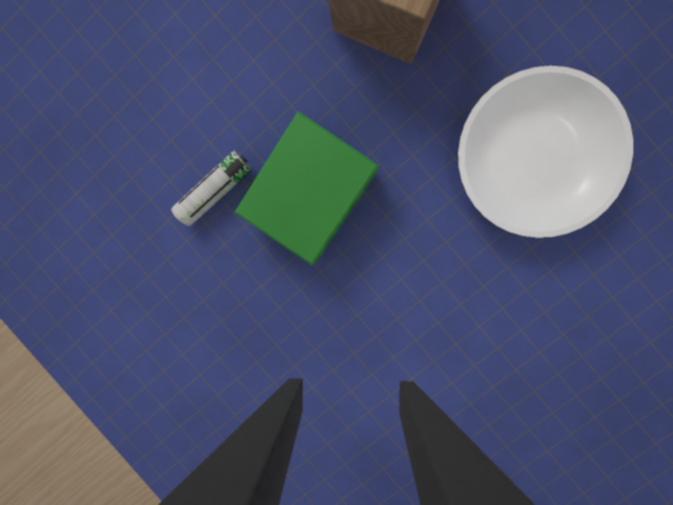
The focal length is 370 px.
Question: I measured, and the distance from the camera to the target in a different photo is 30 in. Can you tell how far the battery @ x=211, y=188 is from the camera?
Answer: 8.2 in.

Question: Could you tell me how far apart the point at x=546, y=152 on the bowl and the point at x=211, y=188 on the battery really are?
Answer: 7.3 in.

